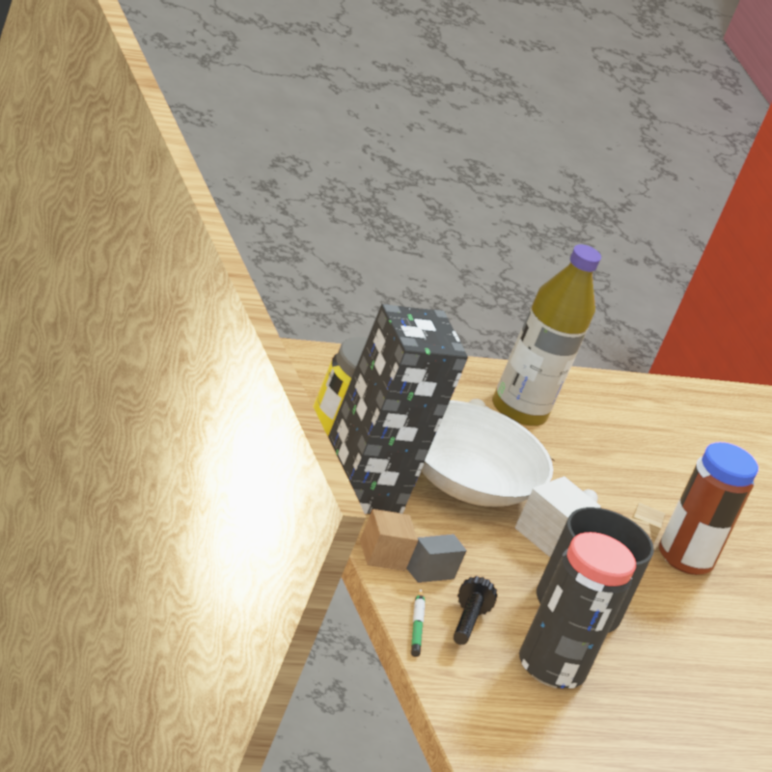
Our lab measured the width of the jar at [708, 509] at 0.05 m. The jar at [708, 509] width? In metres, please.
0.05 m
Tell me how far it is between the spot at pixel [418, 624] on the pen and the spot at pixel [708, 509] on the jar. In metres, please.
0.31 m
